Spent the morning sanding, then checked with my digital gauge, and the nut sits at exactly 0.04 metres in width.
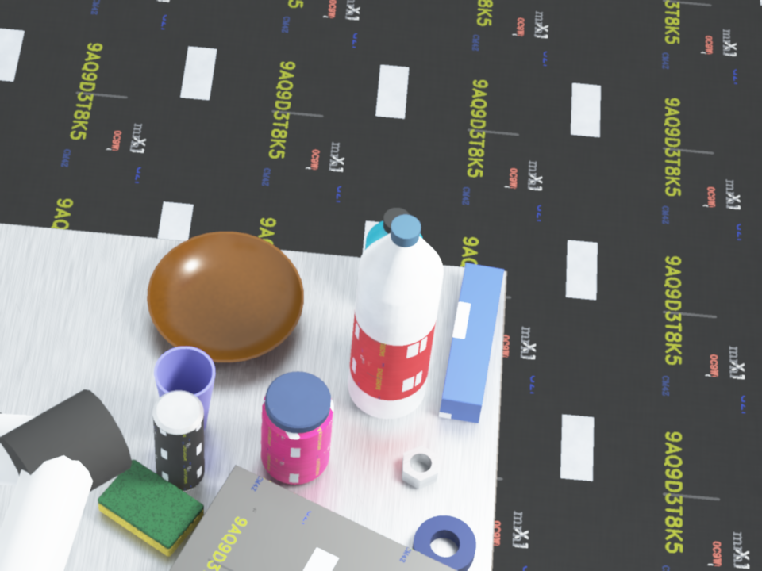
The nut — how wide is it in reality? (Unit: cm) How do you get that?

True span = 4.0 cm (as stated)
So the width is 4.0 cm.
